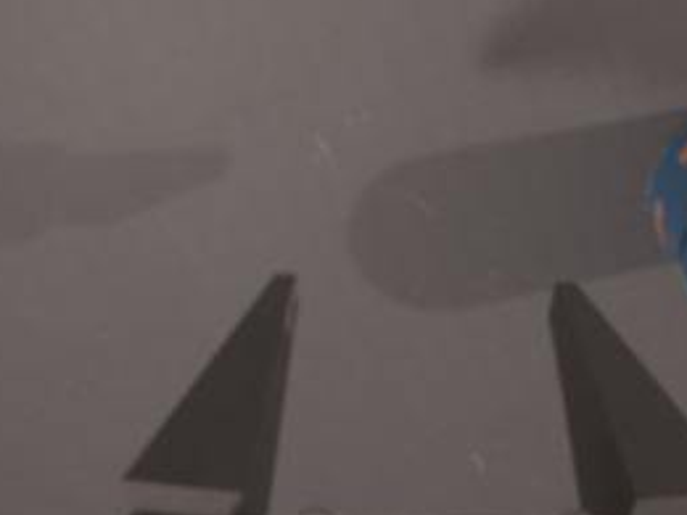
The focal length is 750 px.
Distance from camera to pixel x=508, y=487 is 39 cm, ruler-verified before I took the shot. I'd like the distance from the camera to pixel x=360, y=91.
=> That's 26.6 cm.
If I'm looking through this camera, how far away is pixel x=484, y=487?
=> 39.1 cm.
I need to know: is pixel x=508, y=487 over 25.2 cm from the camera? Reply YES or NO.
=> YES
